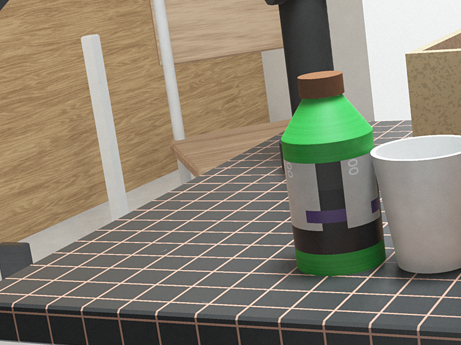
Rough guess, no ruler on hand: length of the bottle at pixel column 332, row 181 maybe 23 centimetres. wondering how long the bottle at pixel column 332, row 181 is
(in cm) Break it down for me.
Depth ~ 69.1 cm
Endpoints: (319, 71), (343, 274)
Span in the image = sqrt((343 - 319)**2 + (274 - 71)**2) = 204 px
Focal length ~ 1050 px
Actual span = depth * span in the image / focal length = 69.1 * 204 / 1050 = 13.4 cm
